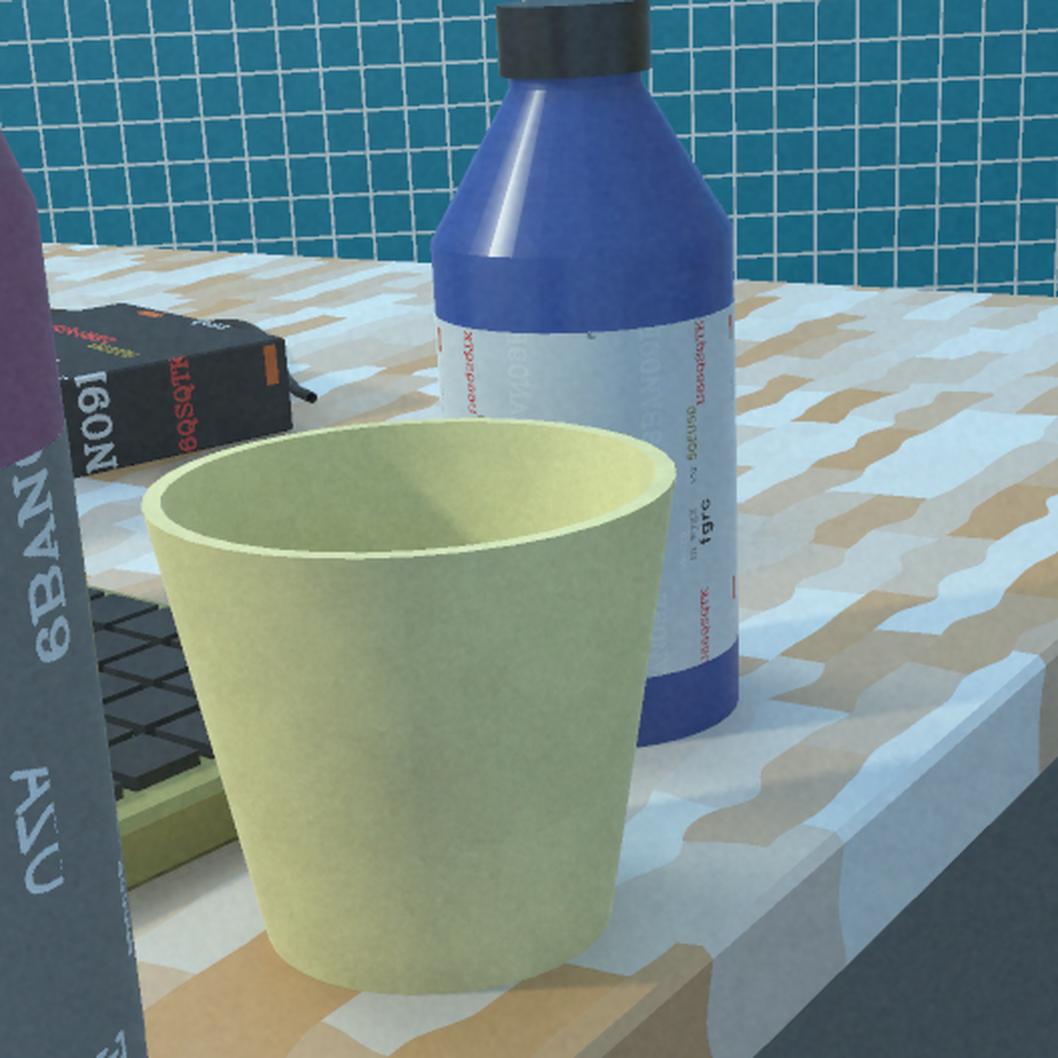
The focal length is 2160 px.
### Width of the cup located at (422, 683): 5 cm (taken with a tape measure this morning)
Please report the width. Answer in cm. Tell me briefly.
It's 5 cm, as stated.

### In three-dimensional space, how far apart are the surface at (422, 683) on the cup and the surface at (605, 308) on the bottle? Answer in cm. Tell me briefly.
Straight line: 9 cm.

